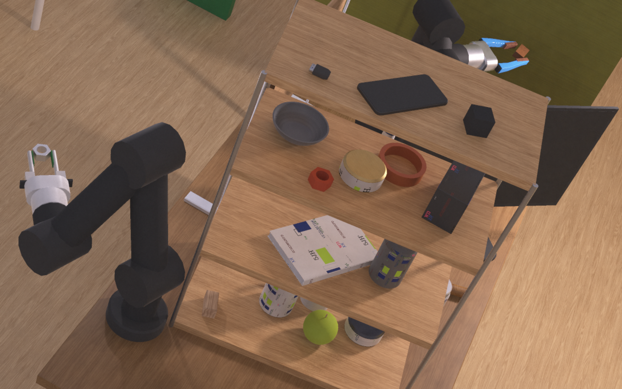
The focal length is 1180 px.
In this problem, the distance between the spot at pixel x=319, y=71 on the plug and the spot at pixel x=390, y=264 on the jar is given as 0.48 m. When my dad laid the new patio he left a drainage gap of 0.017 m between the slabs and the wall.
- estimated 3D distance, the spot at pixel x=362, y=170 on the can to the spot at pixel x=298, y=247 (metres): 0.25
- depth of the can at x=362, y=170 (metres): 2.16
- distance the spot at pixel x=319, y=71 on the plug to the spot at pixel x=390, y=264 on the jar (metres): 0.48
